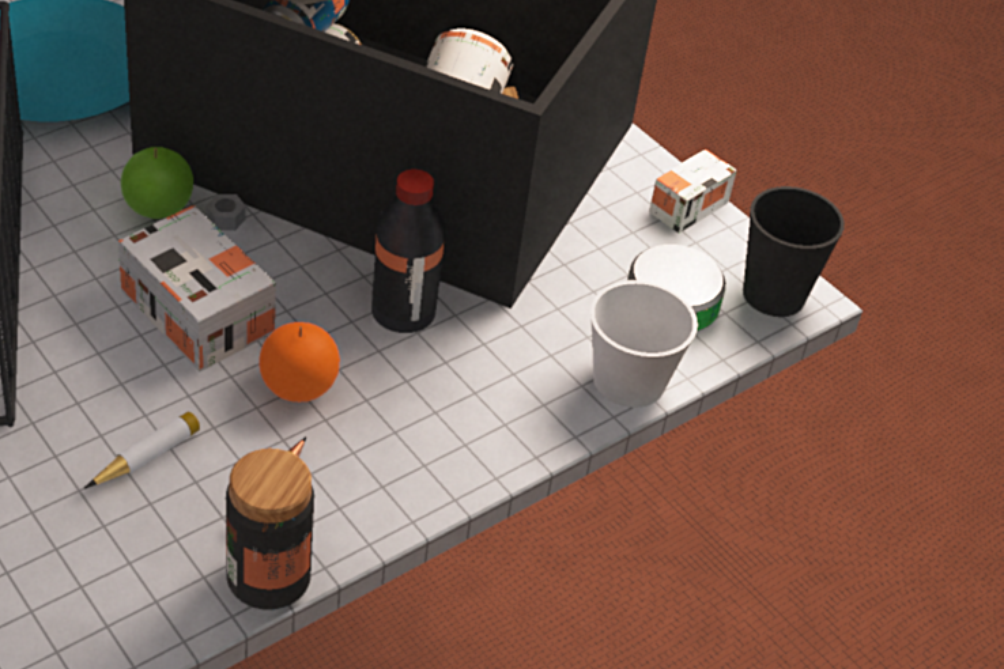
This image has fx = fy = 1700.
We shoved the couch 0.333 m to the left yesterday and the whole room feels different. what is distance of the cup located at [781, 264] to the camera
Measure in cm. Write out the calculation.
True size: about 11.4 cm
Edge pixels: (752, 307), (810, 191)
Apparent size = sqrt((810 - 752)^2 + (307 - 191)^2) = 130 px
Distance = focal length * true size / apparent size = 1700 * 11.4 / 130 = 149.1 cm
